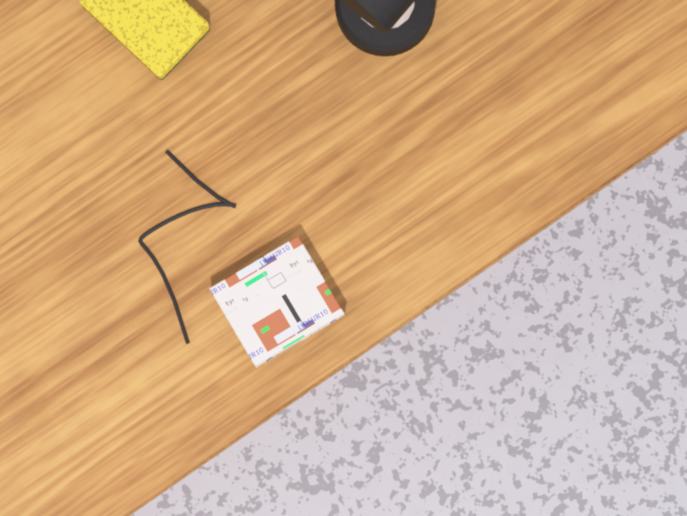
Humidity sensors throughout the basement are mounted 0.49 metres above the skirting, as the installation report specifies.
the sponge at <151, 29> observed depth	2.56 metres.
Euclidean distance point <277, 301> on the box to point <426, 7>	0.27 metres.
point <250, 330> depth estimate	2.53 metres.
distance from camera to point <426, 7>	2.54 metres.
